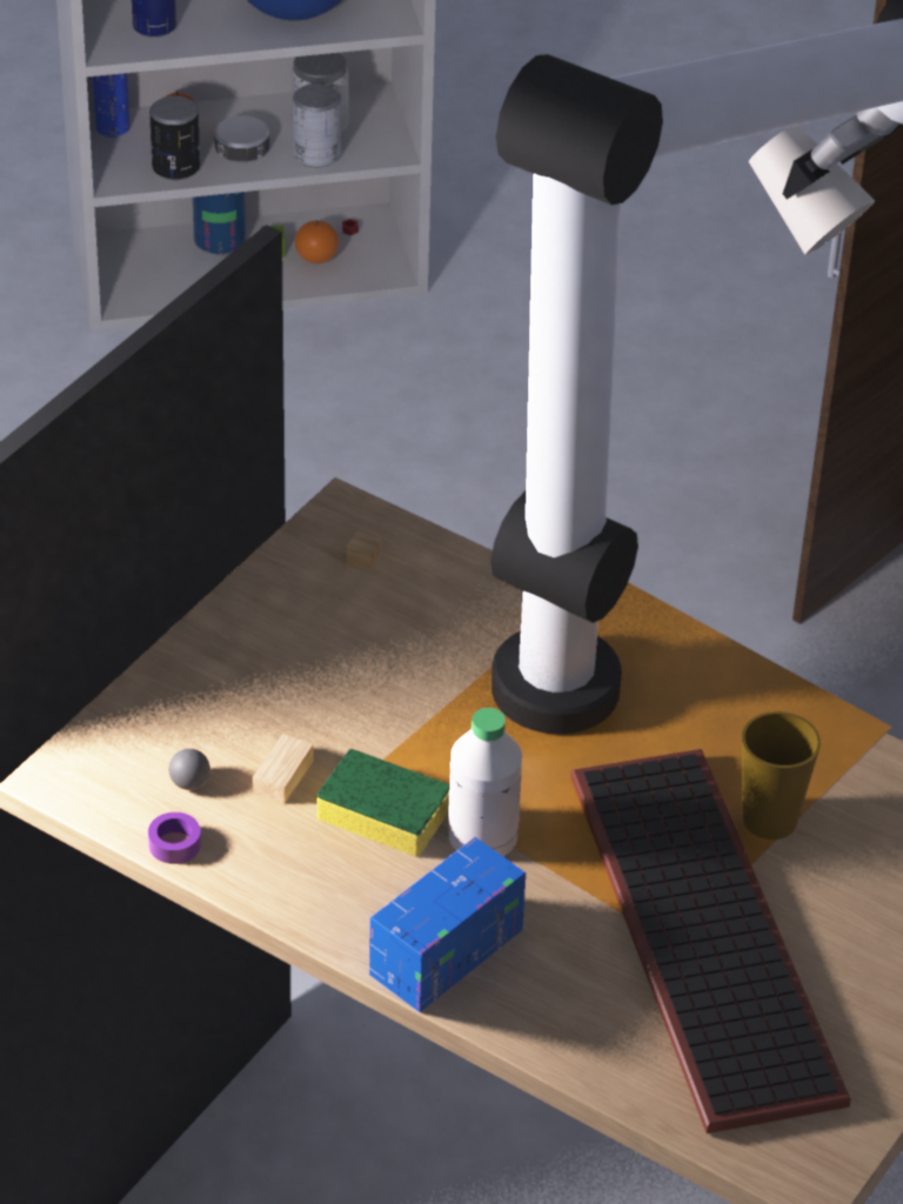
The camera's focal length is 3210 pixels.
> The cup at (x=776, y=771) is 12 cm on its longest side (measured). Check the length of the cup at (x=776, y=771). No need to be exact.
12 cm end to end.
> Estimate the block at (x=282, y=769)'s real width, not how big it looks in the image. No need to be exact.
4 cm
